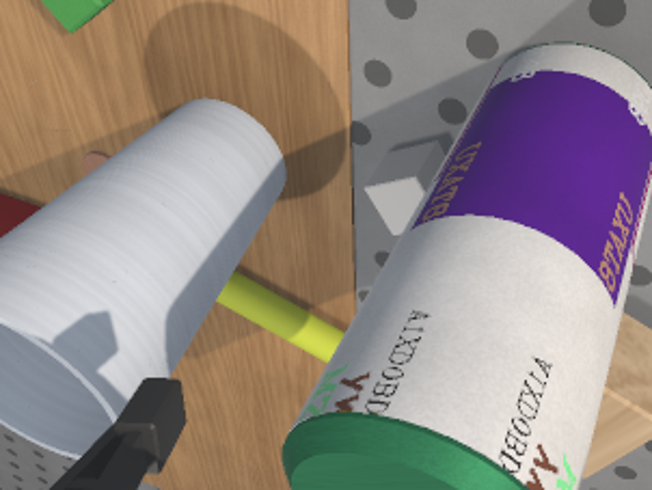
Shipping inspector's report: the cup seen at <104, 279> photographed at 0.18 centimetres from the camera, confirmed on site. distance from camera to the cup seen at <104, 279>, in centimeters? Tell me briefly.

About 21.4 centimetres, going by the photo. Is 0.18 centimetres a typo?

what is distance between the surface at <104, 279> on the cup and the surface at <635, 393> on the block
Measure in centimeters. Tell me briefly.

My estimate is 16.5 centimetres.

